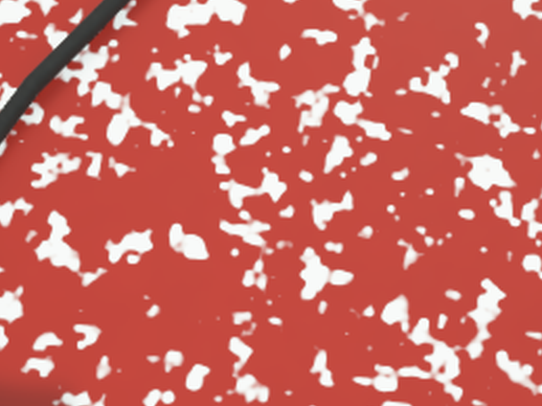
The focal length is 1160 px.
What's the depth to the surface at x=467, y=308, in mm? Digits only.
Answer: 237
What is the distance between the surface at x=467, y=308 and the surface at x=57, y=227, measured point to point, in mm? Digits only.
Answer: 88
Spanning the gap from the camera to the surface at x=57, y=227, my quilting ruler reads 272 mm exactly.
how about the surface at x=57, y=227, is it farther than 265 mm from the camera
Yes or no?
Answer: Yes.
